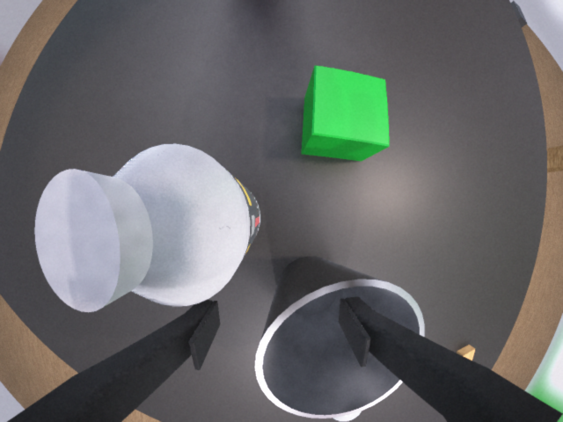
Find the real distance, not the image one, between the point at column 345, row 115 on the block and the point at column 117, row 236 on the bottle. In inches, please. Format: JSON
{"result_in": 5.8}
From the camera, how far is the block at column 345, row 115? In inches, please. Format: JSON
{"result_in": 5.6}
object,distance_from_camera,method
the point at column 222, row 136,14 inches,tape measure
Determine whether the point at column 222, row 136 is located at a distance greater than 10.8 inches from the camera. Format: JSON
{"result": true}
